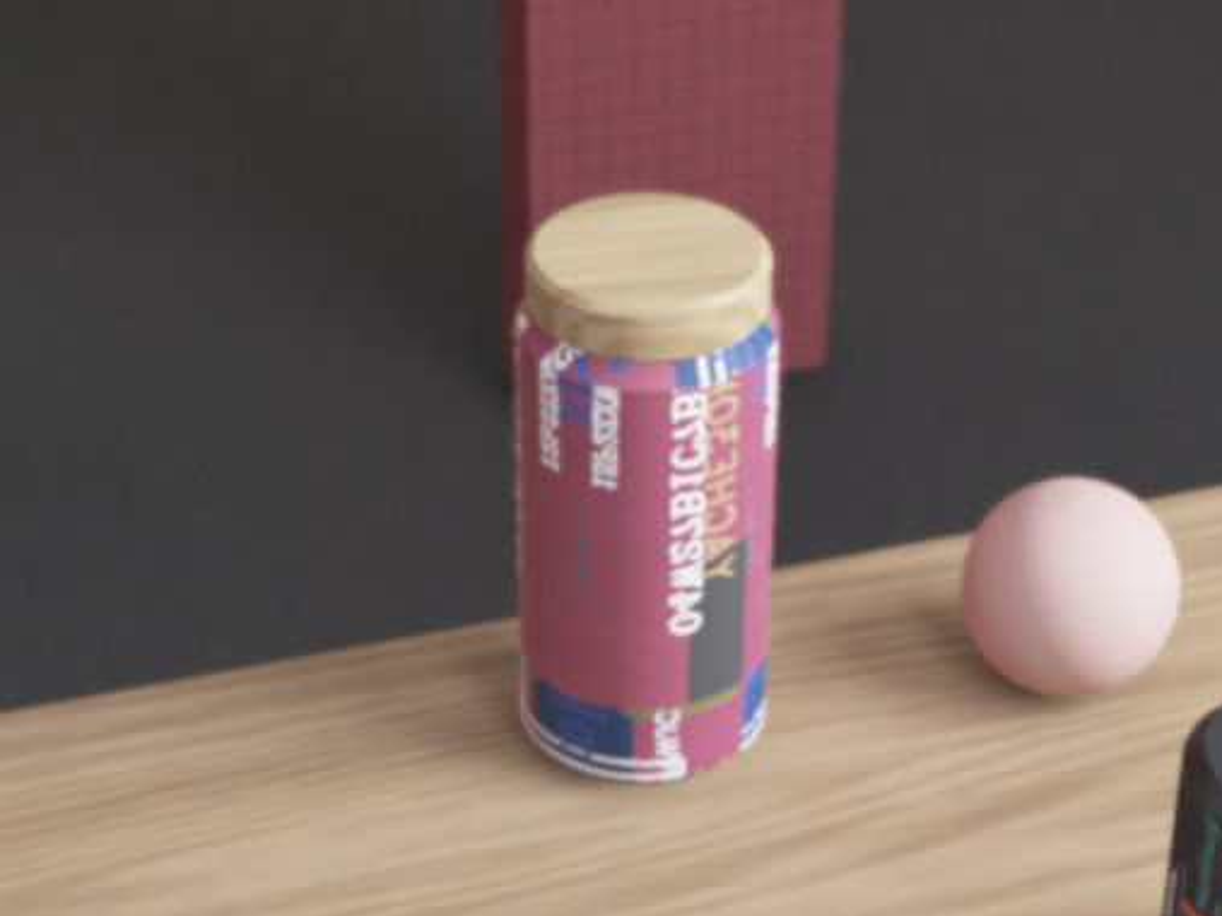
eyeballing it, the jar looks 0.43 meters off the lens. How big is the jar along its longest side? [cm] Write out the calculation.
Depth ≈ 83.2 cm
Edges: (647, 194), (647, 782)
Span in the image = 782 − 194 = 588 px
Focal length ≈ 3390 px
True span = depth × span in the image / focal length = 83.2 × 588 / 3390 = 14.4 cm
